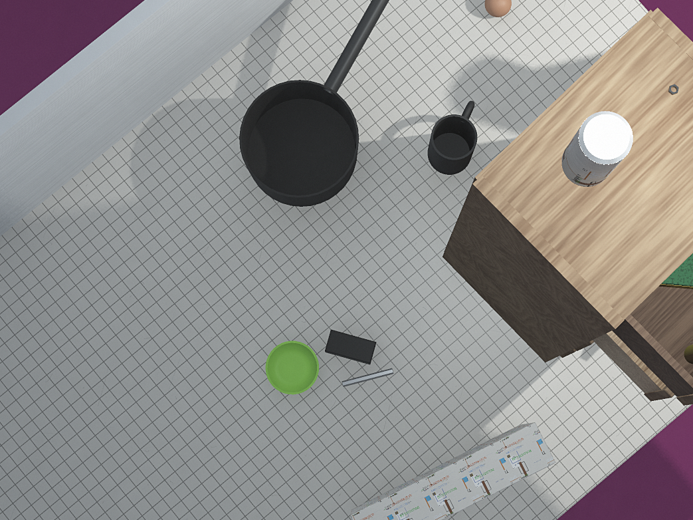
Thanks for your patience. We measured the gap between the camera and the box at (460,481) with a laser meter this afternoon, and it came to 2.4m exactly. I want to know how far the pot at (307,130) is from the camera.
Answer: 2.71m.
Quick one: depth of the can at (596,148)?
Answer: 1.79m.
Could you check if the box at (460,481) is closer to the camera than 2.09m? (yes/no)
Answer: No.
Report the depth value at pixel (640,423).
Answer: 2.65m.
